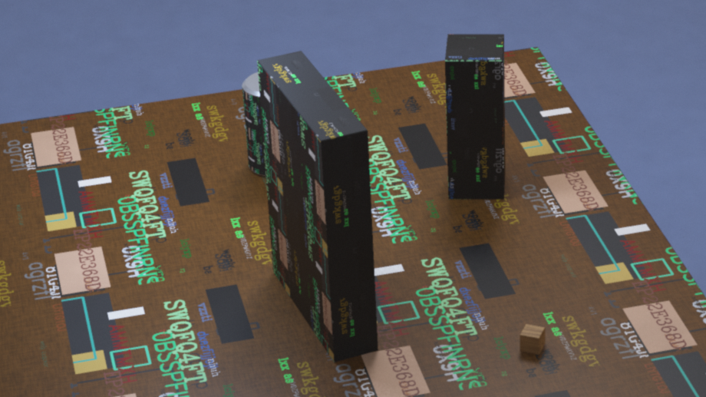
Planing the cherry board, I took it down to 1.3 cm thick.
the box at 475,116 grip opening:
7 cm
